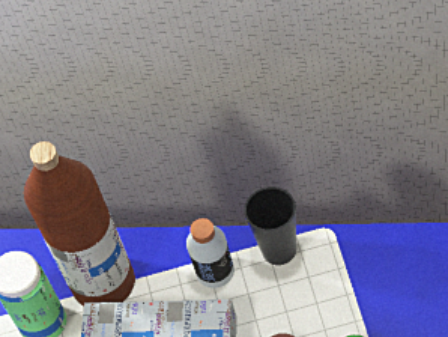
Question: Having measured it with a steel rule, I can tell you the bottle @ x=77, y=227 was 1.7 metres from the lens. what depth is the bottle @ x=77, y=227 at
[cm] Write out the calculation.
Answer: Depth ≈ 170.0 cm (from the question)
Answer: 170.0 cm
